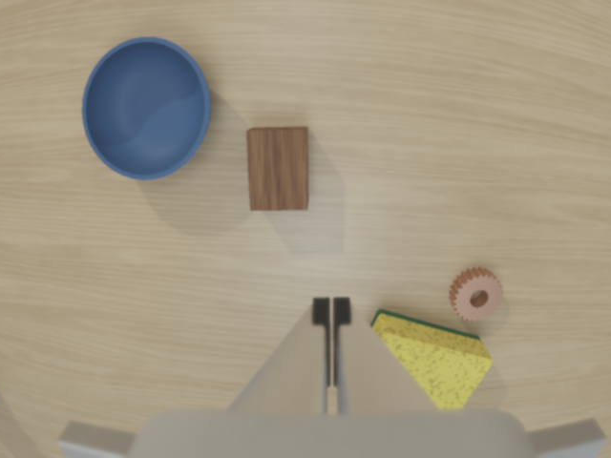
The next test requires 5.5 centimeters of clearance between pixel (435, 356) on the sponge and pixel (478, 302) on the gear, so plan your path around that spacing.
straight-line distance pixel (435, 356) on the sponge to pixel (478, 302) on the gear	5 centimeters
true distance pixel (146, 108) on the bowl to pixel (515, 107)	22.9 centimeters
